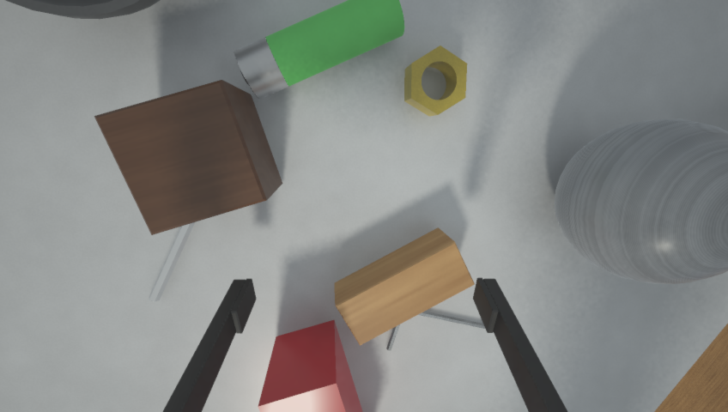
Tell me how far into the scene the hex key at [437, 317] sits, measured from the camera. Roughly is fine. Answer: 7 in.
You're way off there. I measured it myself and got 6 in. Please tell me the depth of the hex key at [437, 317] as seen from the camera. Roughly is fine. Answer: 6 in.
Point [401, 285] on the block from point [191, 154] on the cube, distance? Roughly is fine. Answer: 3 in.
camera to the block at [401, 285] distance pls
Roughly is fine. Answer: 5 in.
